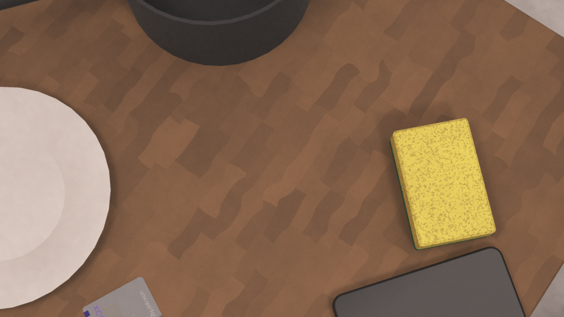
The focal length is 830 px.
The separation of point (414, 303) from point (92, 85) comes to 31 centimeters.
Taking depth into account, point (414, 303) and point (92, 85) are 31 centimeters apart.
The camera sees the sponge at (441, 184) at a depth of 62.8 centimeters.
